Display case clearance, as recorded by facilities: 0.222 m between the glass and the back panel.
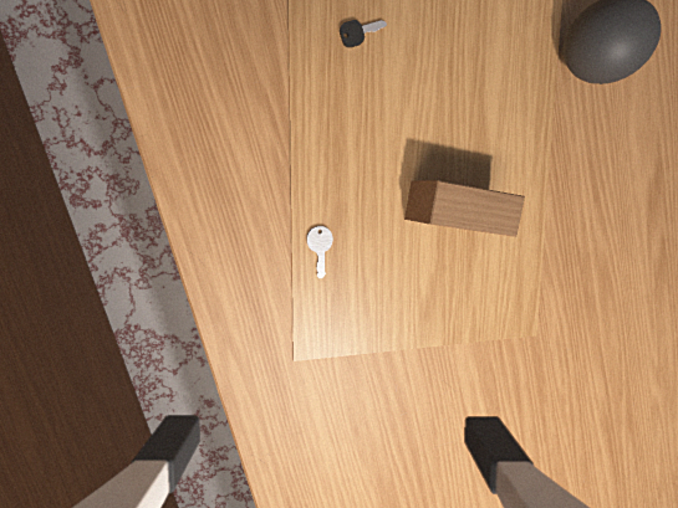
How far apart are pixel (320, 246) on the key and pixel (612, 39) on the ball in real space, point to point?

about 0.275 m

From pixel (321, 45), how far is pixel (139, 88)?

about 0.138 m

